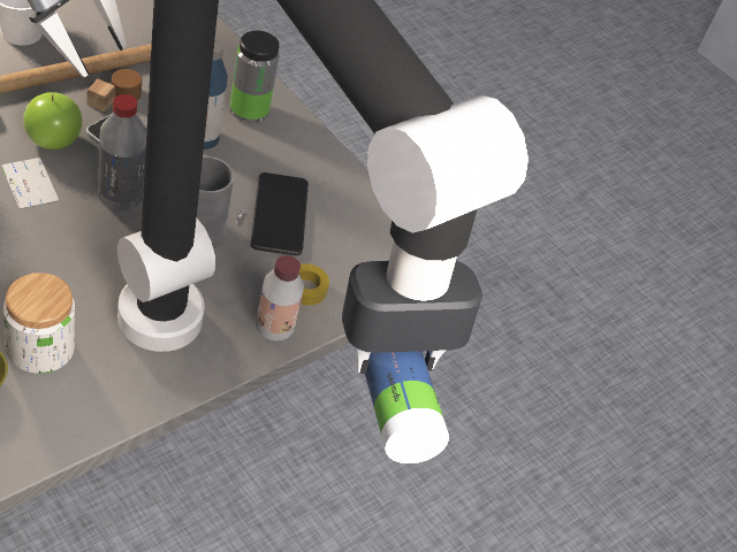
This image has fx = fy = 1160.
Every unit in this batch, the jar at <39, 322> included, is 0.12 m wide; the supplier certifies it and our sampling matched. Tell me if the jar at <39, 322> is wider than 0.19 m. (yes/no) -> no
